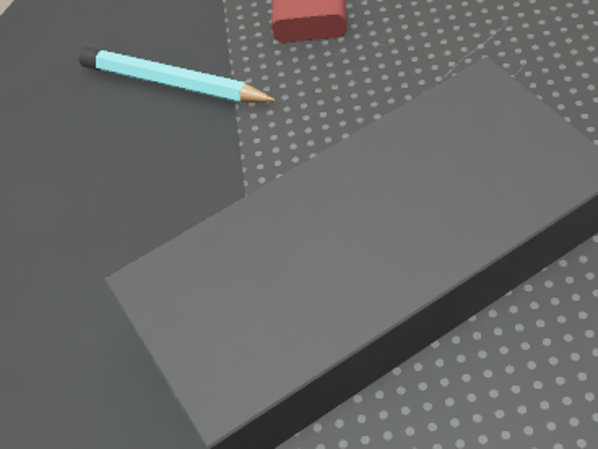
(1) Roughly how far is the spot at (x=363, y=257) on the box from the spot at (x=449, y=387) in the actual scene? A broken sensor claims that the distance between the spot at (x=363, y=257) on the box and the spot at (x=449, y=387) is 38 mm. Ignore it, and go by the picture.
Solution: Approximately 58 mm.
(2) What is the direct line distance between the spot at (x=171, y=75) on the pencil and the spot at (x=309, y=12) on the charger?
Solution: Approximately 75 mm.
